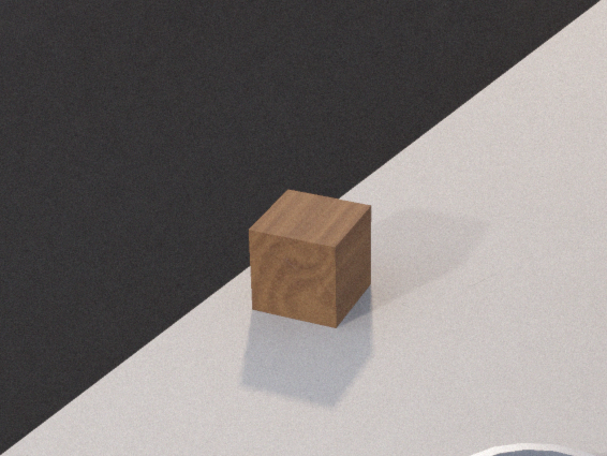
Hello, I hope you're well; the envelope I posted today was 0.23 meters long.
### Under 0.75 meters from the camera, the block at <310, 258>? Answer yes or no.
Yes.

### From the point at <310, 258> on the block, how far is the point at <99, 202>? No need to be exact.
About 0.36 meters.

